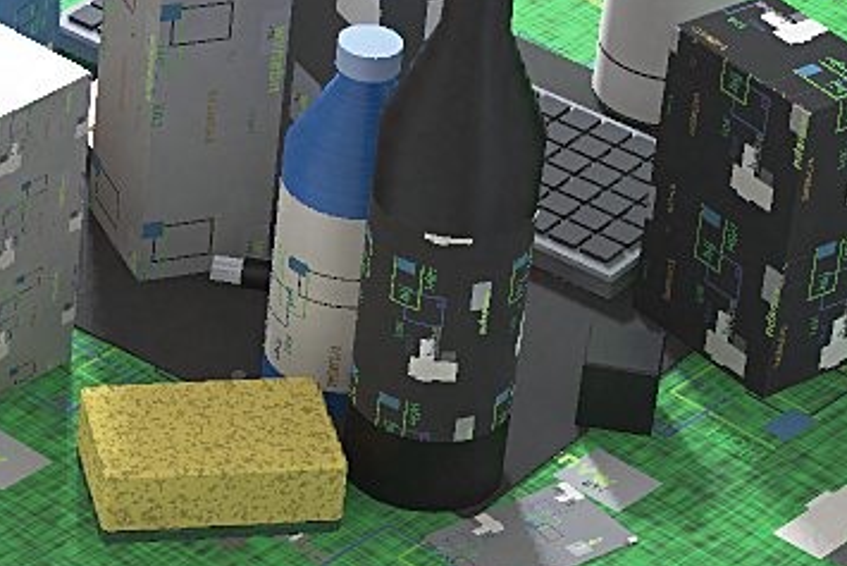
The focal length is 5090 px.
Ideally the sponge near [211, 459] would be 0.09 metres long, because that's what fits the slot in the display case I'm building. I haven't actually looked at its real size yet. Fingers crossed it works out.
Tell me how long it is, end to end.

0.12 metres.

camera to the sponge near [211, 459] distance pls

2.3 metres.

